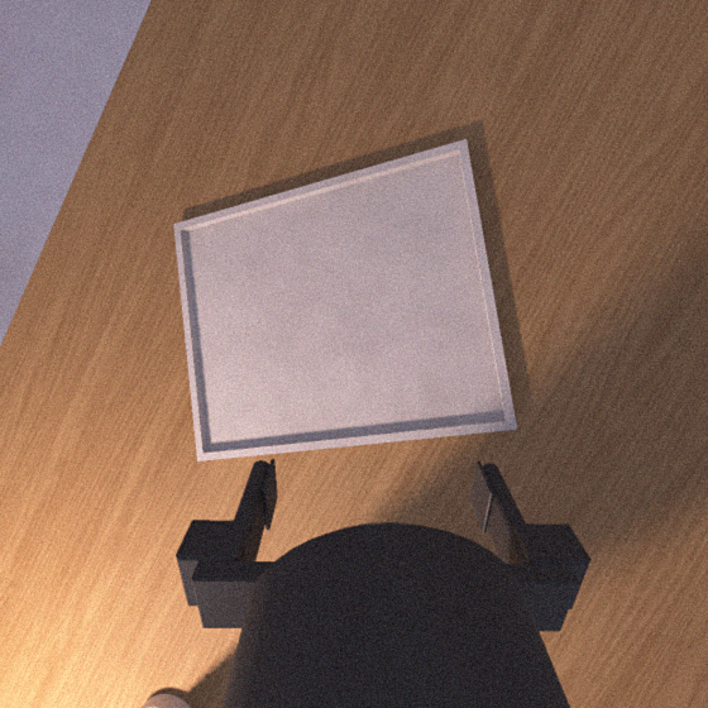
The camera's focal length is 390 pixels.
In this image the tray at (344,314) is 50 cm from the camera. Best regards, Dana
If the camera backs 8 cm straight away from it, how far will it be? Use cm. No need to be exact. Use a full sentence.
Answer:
It works out to 58 cm.
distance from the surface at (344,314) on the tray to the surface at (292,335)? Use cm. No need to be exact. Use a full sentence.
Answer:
A string stretched from the surface at (344,314) on the tray to the surface at (292,335) would measure 8 cm.
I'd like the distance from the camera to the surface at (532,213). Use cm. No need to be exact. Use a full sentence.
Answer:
Measured from the camera, the surface at (532,213) is 45 cm away.
